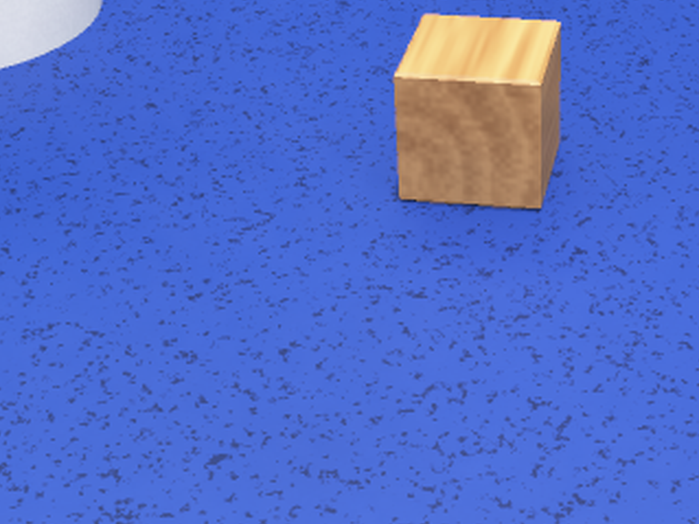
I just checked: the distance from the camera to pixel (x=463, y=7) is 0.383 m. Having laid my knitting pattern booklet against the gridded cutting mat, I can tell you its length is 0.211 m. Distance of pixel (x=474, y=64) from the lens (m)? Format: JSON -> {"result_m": 0.302}
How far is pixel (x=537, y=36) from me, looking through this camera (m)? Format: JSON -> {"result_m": 0.31}
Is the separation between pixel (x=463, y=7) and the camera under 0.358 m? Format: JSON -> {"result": false}
